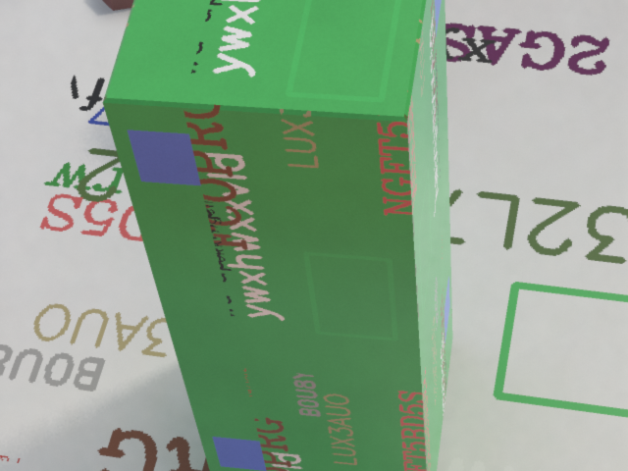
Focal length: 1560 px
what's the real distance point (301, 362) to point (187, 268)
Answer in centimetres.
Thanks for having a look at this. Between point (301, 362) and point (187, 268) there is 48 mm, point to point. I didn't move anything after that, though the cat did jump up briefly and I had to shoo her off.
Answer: It's 4.8 cm, as stated.
